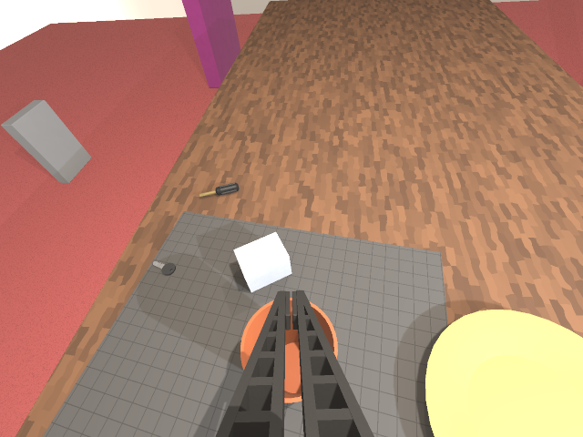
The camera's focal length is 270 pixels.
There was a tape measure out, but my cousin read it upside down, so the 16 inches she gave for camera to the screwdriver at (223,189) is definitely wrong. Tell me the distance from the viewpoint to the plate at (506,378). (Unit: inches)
11.6 inches.
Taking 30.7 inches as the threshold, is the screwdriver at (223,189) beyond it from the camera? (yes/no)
No.
